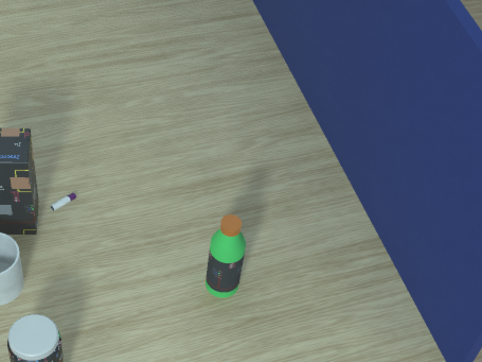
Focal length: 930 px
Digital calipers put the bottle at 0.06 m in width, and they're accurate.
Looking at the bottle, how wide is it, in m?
0.06
